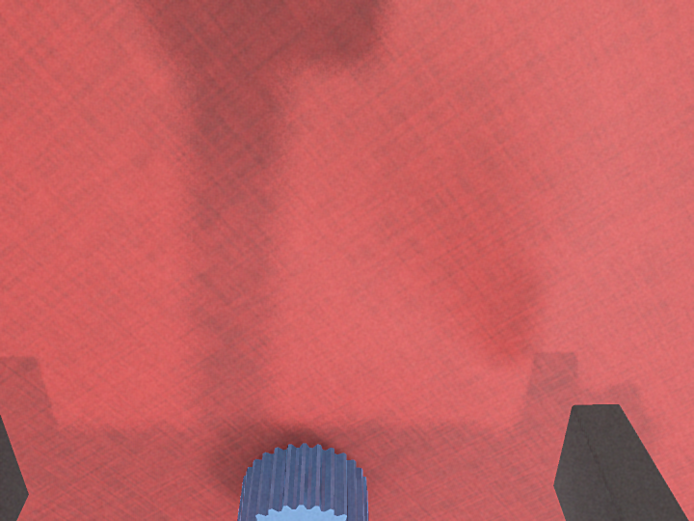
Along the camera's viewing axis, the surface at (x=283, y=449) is 6.6 inches out.
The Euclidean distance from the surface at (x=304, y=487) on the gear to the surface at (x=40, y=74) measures 4 inches.
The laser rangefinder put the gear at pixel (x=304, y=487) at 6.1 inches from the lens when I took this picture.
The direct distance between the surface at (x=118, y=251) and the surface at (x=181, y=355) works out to 1.1 inches.
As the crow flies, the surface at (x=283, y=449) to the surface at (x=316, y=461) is 0.4 inches.
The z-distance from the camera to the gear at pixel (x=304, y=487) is 6.1 inches.
